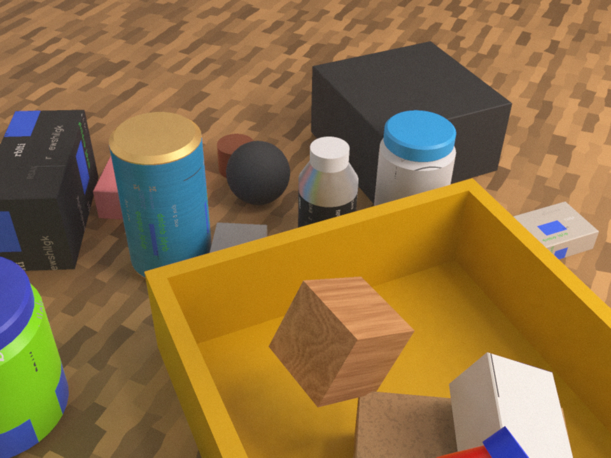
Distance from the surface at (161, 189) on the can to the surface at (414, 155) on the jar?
Approximately 19.3 cm
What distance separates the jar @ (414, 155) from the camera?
Approximately 56.2 cm
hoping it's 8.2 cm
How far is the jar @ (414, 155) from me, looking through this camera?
Approximately 56.2 cm
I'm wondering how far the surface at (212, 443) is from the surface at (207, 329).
Approximately 13.5 cm
